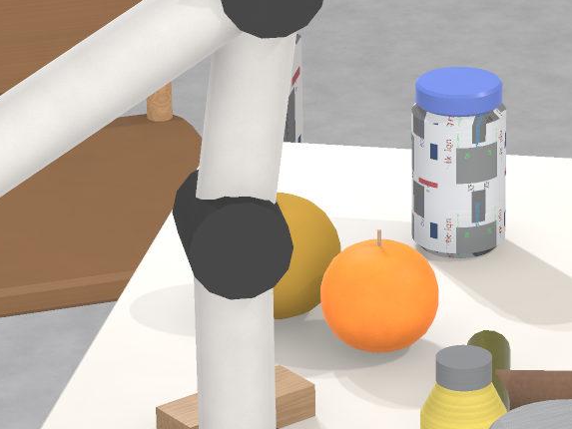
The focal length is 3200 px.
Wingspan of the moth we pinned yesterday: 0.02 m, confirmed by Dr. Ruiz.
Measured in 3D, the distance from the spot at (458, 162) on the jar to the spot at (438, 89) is 0.05 m.
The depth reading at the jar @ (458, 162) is 2.05 m.
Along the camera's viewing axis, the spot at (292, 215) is 1.97 m out.
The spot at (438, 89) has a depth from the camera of 2.05 m.
